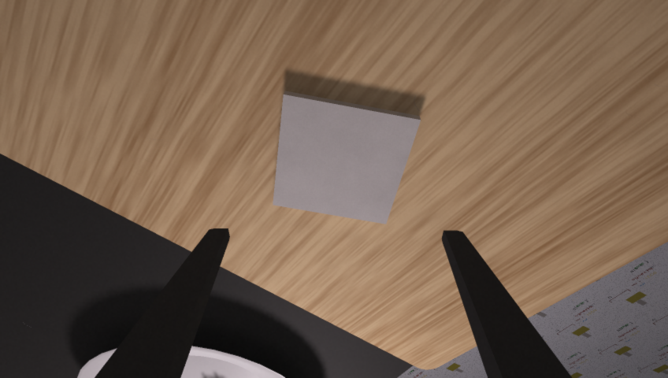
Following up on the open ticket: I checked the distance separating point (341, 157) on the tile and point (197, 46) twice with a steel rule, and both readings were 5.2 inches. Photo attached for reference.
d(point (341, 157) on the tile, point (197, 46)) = 5.2 inches
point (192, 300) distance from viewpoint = 5.5 inches
